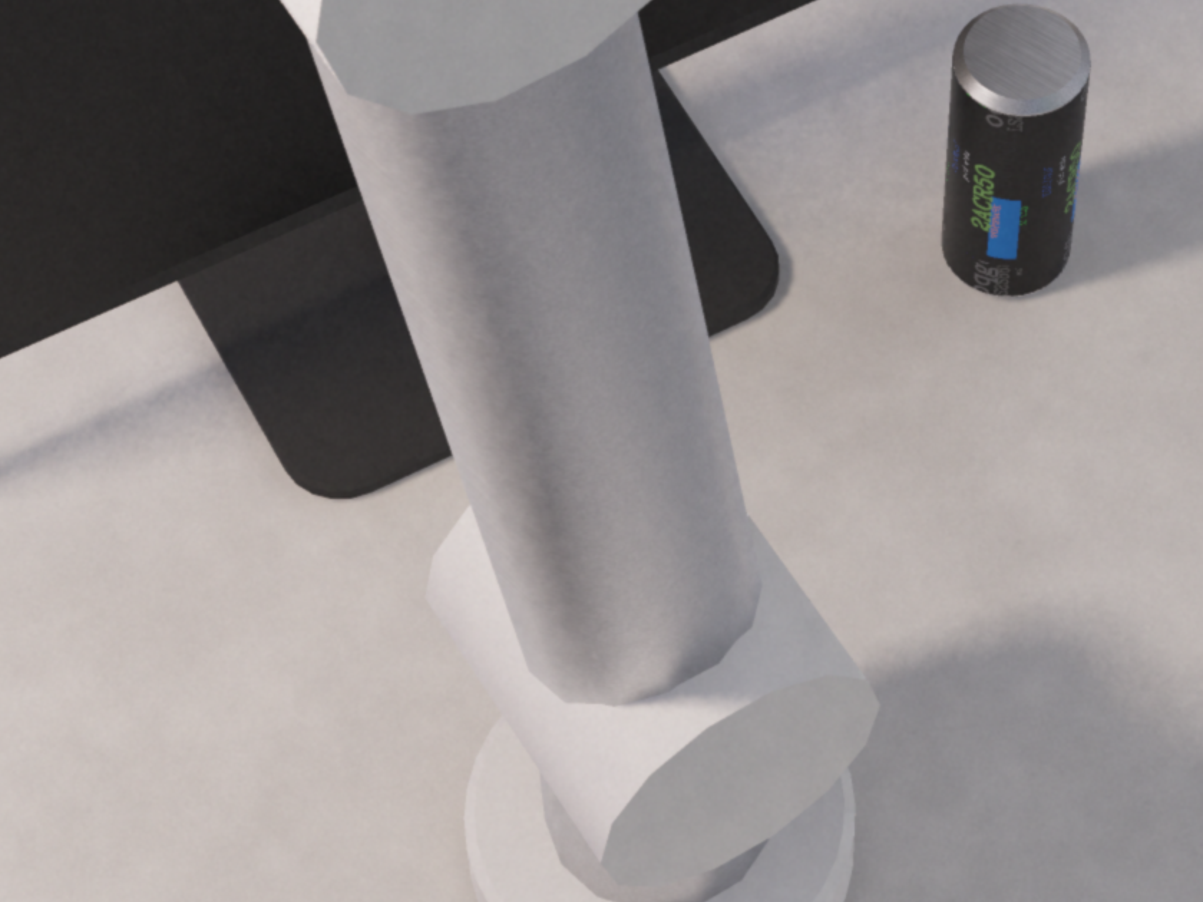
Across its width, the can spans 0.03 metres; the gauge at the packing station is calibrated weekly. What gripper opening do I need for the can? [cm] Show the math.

Real span ≈ 3.0 cm (given)
Answer: 3.0 cm
